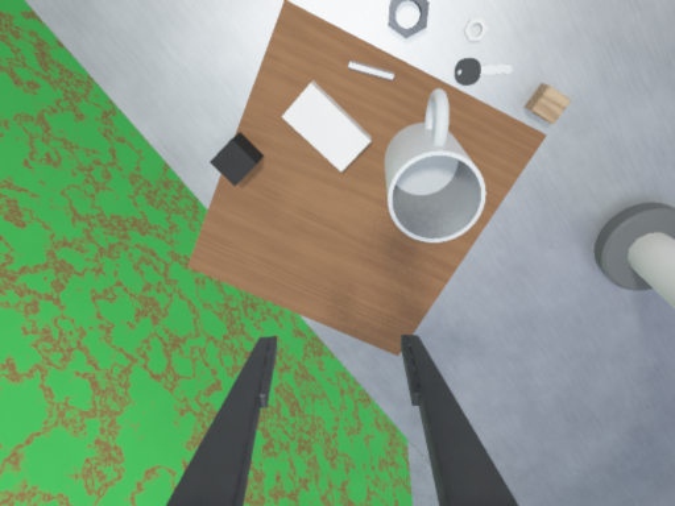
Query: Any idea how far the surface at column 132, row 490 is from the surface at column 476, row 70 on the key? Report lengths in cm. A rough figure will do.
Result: 68 centimetres
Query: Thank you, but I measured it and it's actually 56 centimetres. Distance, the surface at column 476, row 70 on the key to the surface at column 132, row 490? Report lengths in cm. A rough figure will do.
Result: 56 centimetres
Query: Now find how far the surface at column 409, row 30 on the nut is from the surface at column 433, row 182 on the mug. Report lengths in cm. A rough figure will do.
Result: 12 centimetres
